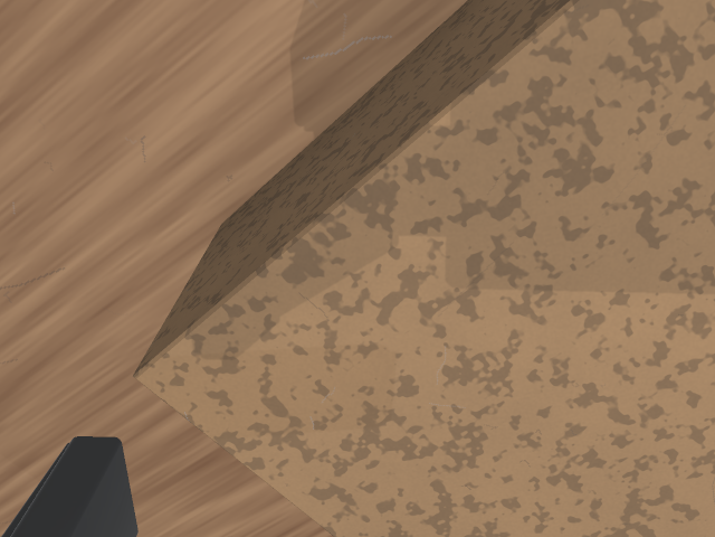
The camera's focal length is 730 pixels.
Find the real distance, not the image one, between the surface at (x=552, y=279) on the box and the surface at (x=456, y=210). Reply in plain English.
A string stretched from the surface at (x=552, y=279) on the box to the surface at (x=456, y=210) would measure 2.3 centimeters.
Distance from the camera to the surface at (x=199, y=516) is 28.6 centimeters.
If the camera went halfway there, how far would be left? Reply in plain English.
Going by the figure you gave, it's 14.3 centimeters.
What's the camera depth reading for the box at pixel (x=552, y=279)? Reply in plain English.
Relative to the camera, the box at pixel (x=552, y=279) sits at a depth of 13.8 centimeters.
